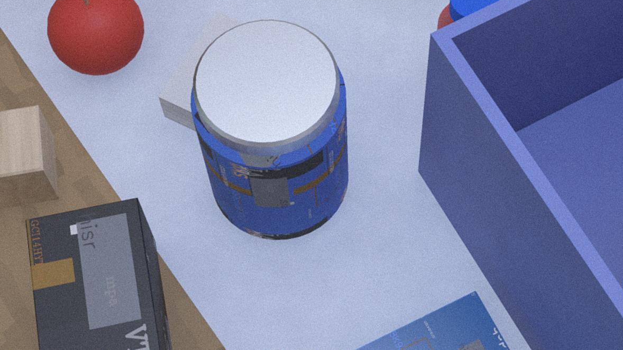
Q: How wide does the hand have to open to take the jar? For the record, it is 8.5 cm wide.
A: 8.5 cm
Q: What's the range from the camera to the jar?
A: 65.9 cm
